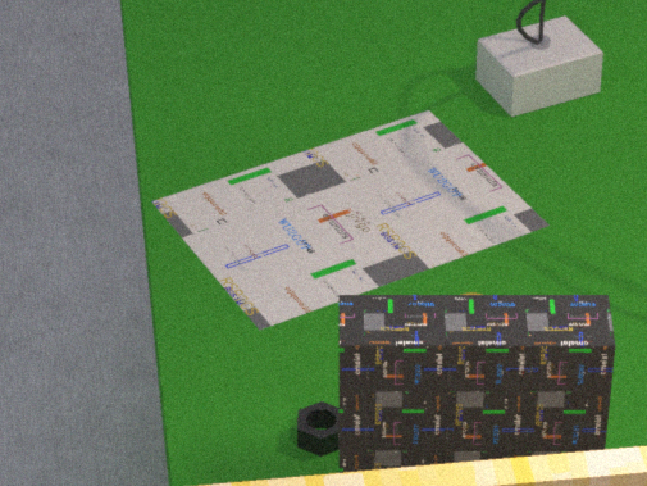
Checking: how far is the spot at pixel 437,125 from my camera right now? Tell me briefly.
7.2ft.
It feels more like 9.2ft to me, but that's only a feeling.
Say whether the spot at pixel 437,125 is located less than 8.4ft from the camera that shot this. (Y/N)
Y.
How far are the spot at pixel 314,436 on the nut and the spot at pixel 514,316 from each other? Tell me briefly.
Around 1.1ft, point to point.
